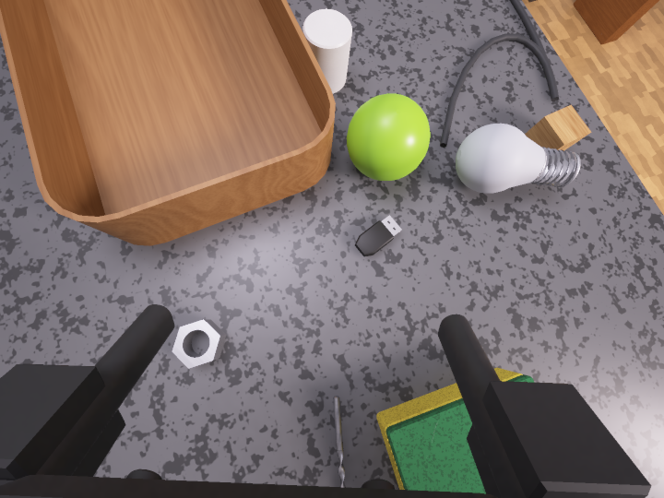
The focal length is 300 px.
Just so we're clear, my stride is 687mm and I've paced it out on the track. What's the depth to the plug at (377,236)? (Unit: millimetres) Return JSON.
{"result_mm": 210}

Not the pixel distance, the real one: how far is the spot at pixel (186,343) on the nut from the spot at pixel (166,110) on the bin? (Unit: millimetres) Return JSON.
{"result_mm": 177}

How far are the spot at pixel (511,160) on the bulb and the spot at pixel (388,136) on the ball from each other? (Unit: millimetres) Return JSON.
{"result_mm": 82}

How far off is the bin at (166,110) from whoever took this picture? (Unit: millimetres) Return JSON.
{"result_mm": 230}

